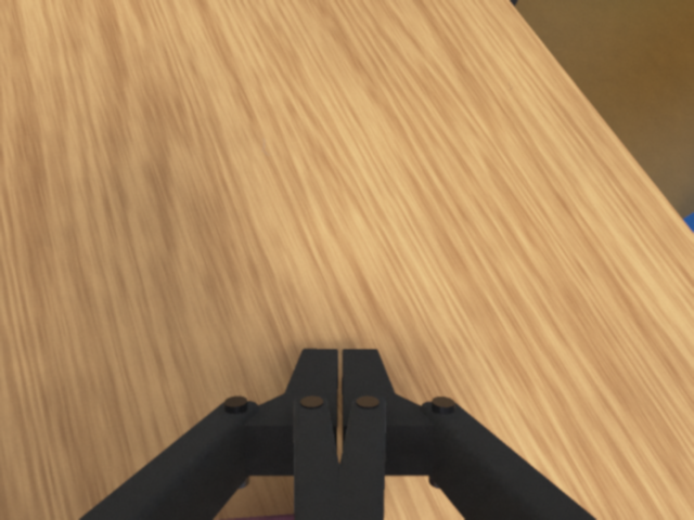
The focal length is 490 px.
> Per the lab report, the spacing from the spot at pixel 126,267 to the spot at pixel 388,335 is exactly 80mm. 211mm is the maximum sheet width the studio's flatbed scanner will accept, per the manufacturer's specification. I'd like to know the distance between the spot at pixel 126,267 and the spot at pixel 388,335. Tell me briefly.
It comes to 80mm.
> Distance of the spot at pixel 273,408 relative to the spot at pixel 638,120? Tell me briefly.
It comes to 1762mm.
